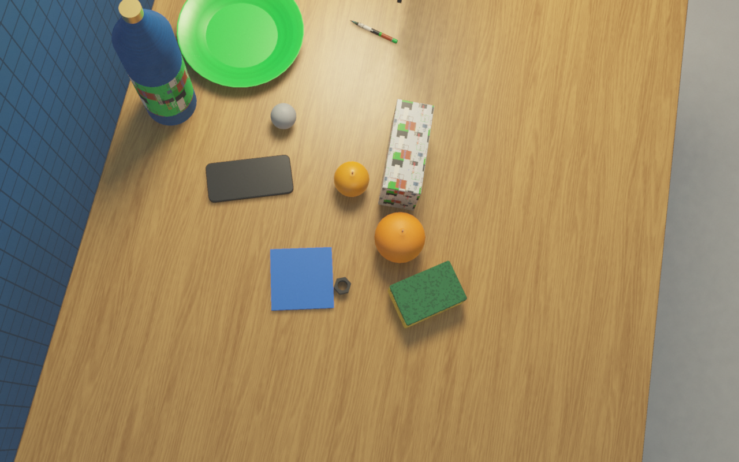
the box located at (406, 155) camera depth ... 1.25 m
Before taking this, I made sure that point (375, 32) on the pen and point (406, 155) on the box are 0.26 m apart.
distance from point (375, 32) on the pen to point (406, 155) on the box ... 0.26 m
